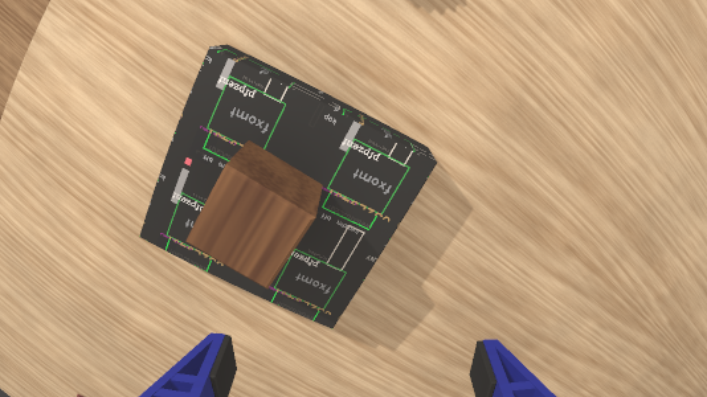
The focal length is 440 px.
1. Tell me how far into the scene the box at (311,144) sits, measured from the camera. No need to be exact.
Approximately 19 centimeters.
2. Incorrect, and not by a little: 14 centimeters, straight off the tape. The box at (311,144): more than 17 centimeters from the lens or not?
no
